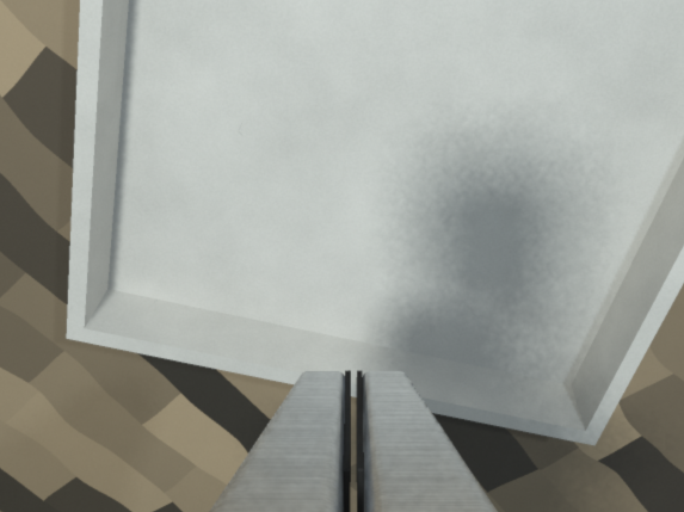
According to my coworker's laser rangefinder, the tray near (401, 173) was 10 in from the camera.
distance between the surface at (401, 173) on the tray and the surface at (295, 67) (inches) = 2
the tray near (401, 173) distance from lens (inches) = 10
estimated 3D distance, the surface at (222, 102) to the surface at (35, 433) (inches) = 7.1
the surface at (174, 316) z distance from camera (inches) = 11
